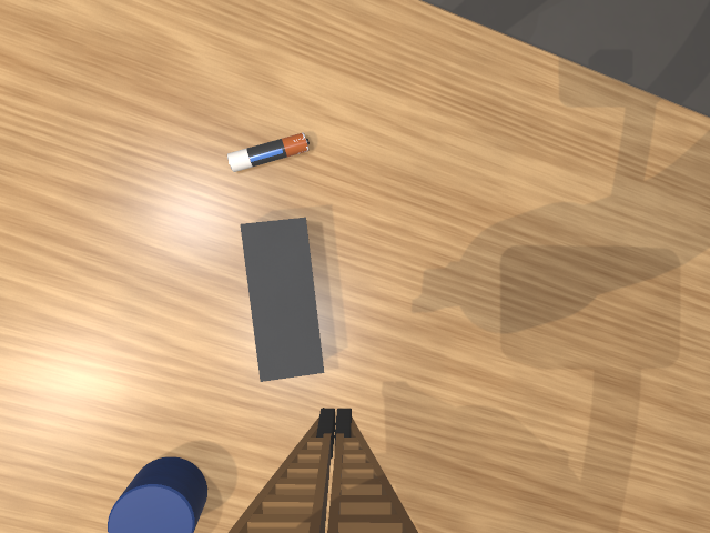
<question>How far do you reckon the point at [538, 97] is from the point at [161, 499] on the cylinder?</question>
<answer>30.8 cm</answer>
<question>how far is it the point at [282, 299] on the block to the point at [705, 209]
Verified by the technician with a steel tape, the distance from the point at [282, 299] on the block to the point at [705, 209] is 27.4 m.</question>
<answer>It looks closer to 27.4 cm, so I'd double-check that 27.4 m.</answer>
